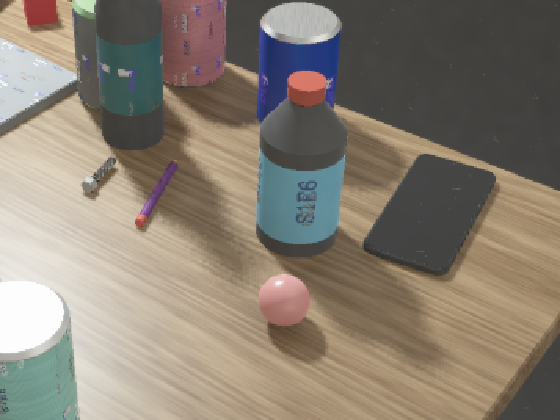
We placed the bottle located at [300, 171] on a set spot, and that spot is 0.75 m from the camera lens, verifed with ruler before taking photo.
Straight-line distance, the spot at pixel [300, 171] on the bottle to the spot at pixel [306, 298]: 0.086 m.
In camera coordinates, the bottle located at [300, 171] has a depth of 0.75 m.
